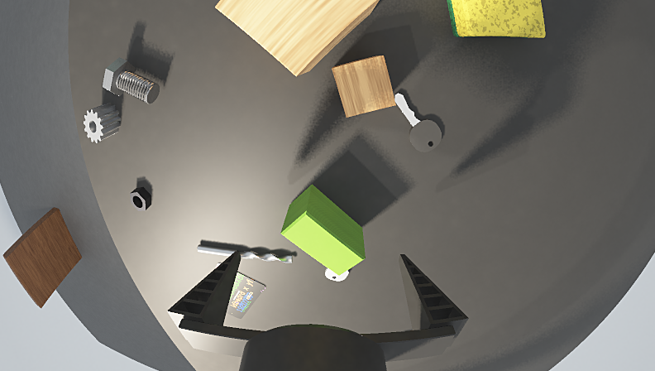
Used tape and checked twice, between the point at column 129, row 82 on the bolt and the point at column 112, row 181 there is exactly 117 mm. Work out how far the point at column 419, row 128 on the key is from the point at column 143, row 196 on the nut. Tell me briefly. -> 231 mm
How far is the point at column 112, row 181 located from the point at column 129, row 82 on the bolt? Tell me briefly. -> Using the given value, 117 mm.
